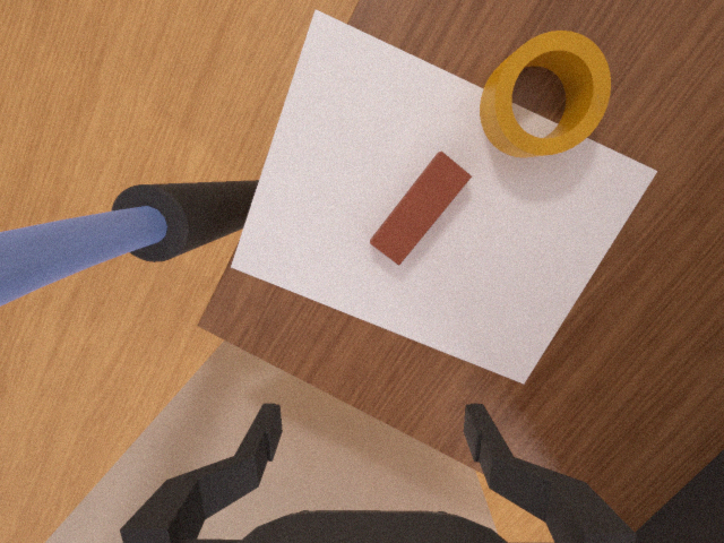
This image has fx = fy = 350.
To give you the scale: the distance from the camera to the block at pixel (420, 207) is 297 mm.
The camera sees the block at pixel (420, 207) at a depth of 297 mm.
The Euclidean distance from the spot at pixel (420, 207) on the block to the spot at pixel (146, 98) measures 765 mm.
